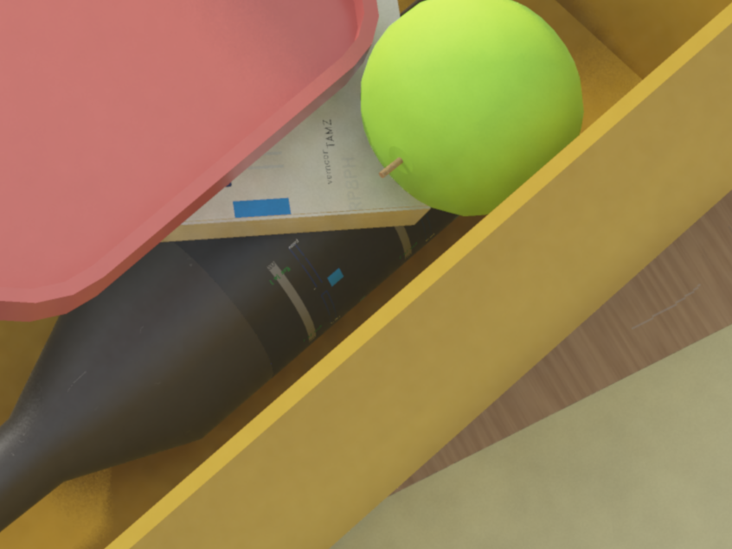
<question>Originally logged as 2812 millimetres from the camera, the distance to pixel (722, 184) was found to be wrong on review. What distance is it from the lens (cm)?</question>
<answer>131.2 centimeters, roughly.</answer>
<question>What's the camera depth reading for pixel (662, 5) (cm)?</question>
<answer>127.6 centimeters or so.</answer>
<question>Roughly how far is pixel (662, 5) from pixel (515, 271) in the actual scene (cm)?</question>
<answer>Just about 14.8 centimeters.</answer>
